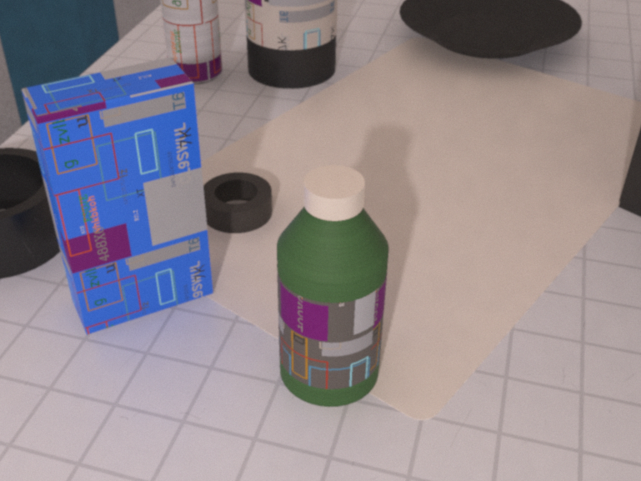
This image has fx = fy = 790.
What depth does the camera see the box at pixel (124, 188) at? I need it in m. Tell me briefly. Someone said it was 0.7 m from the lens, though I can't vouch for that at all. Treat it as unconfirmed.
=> Looks like 0.445 m.
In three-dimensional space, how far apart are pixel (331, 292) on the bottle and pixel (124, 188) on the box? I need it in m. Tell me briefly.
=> My estimate is 0.138 m.
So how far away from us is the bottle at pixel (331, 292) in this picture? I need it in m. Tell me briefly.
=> Somewhere near 0.396 m.
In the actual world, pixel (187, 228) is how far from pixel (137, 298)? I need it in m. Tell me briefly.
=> Around 0.057 m.
